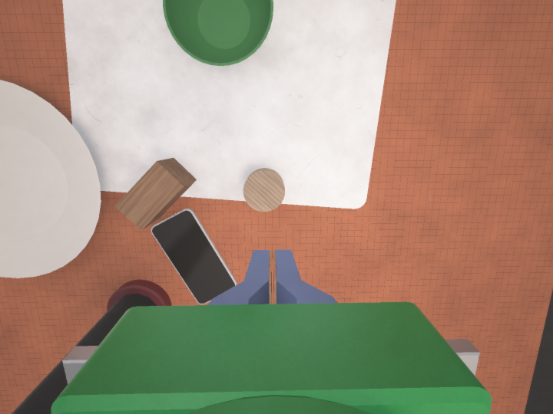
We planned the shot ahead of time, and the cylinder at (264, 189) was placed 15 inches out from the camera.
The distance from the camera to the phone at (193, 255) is 17 inches.
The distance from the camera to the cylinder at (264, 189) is 15 inches.
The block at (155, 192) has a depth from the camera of 14 inches.
